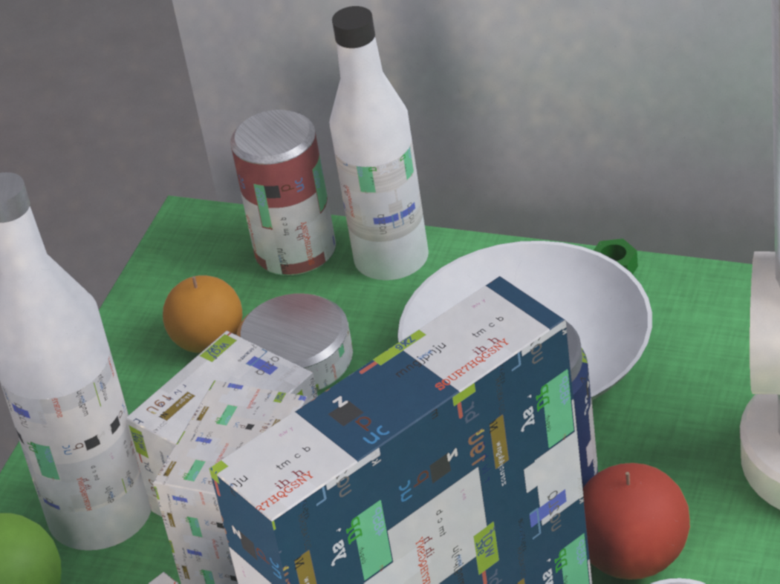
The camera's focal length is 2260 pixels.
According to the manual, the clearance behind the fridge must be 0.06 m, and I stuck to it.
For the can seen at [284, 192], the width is 0.06 m.
